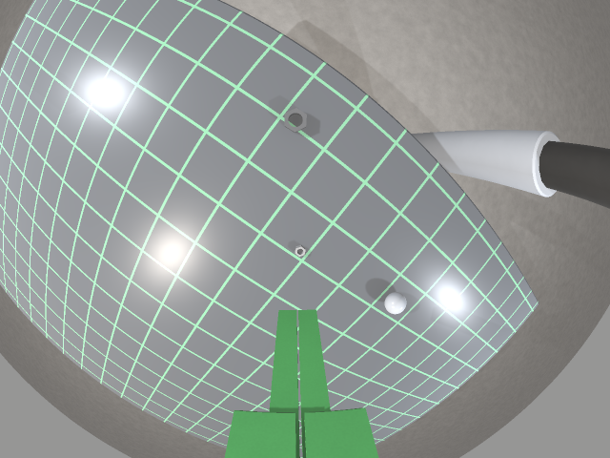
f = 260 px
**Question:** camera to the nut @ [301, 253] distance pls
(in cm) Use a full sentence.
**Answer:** The z-distance from the camera to the nut @ [301, 253] is 25.7 centimeters.

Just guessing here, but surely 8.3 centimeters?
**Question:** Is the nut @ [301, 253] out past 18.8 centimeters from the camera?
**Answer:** Yes

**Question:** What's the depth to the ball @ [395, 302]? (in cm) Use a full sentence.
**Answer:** The depth of the ball @ [395, 302] is 25.9 centimeters.

